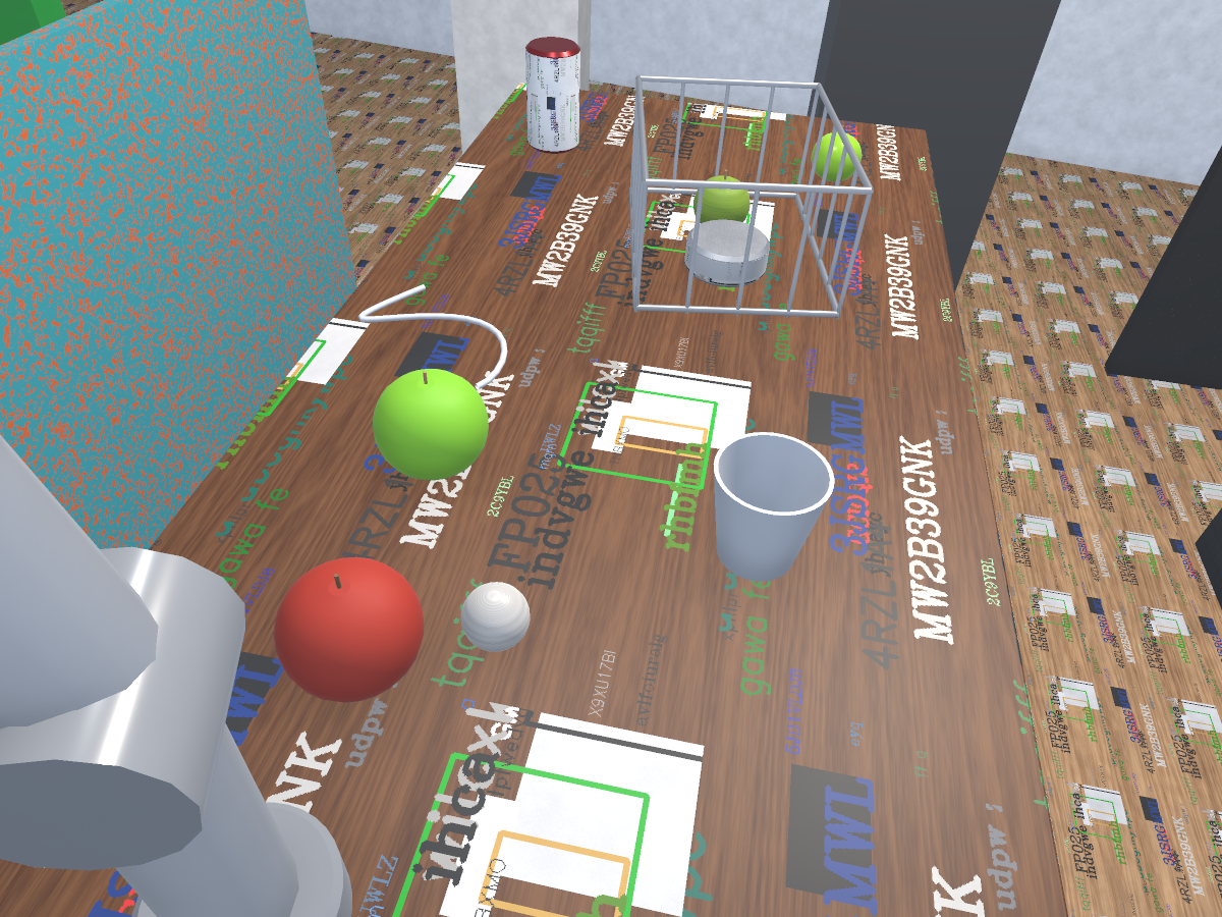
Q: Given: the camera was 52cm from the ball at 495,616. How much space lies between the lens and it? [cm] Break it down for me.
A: Depth = 52.0 cm (your figure)
No estimate is needed, so the answer is 52.0 cm.
